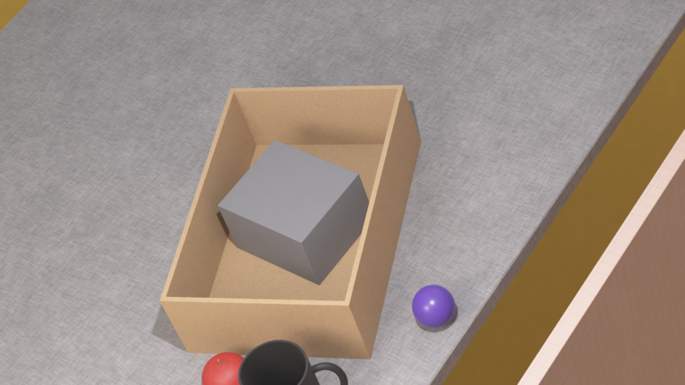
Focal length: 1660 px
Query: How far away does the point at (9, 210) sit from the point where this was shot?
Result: 2.52 metres, roughly.
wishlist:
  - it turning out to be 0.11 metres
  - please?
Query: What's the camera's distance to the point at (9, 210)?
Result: It's about 2.52 metres away.
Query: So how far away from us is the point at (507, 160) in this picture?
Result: Estimated at 2.34 metres.
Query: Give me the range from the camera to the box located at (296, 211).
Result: 2.24 metres or so.
